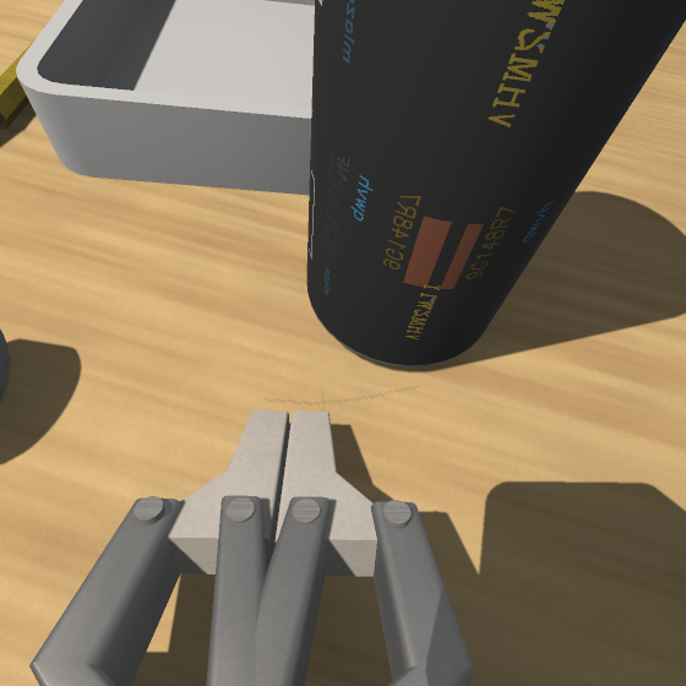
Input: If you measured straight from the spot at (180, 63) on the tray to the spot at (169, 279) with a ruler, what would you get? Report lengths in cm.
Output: 10.8
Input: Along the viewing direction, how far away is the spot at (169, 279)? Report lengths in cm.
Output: 12.8
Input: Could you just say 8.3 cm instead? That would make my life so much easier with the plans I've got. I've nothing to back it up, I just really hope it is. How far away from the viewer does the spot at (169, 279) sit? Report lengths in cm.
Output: 12.8
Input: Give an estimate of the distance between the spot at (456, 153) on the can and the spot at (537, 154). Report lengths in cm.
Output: 1.1
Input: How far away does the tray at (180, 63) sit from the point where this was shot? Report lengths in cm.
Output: 18.1
